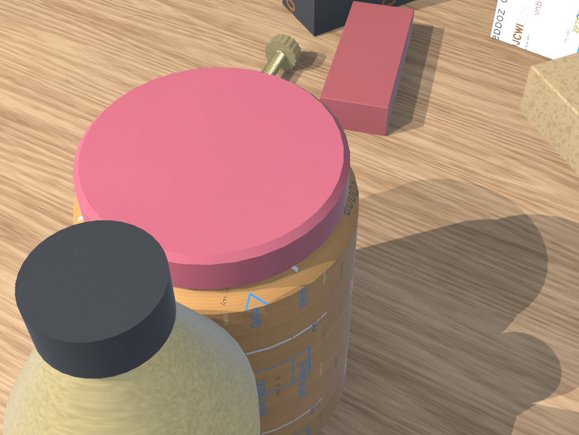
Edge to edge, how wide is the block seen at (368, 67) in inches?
~1.5 in

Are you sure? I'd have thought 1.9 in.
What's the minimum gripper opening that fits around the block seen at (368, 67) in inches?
~1.5 in

